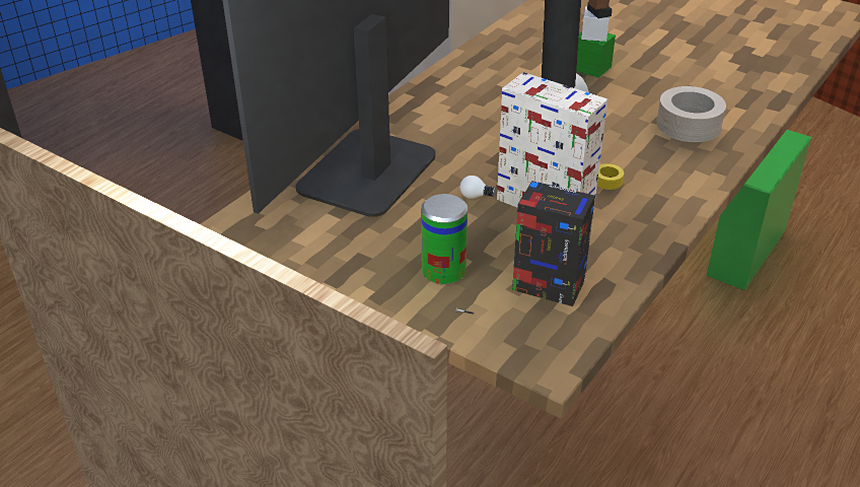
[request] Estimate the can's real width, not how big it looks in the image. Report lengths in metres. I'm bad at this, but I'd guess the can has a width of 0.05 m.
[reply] I'd estimate 0.06 m.
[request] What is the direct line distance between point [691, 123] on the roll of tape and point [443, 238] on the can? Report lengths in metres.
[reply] Roughly 0.59 m in a straight line.
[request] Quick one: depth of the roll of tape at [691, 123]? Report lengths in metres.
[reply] The depth is 1.7 m.
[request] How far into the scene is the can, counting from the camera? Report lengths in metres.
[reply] It's about 1.36 m away.
